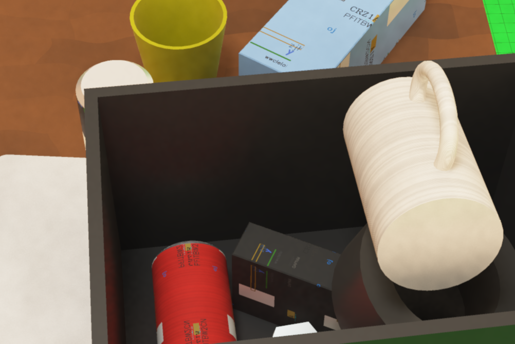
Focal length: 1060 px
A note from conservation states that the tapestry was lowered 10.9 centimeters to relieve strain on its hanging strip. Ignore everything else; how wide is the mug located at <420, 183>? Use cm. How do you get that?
Distance from the camera ~ 61.8 cm
Opposite edges: (361, 202), (475, 160)
Apparent size = sqrt((475 - 361)**2 + (202 - 160)**2) = 121 px
True size = distance from the camera * apparent size / focal length = 61.8 * 121 / 1060 = 7.1 cm
